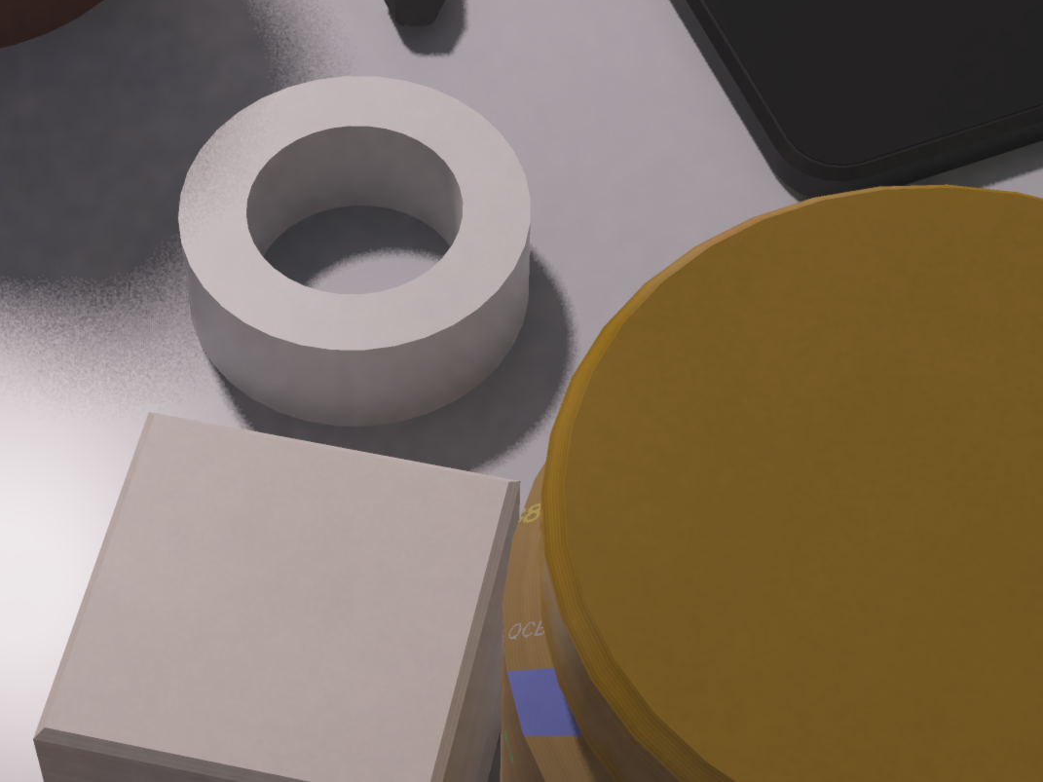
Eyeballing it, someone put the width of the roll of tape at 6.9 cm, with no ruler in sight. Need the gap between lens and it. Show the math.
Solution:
True span ≈ 5.1 cm
Endpoints: (182, 251), (529, 251)
Span in the image = 529 - 182 = 347 px
Focal length ≈ 2920 px
Depth = focal length · true span / span in the image = 2920 · 5.1 / 347 = 42.9 cm
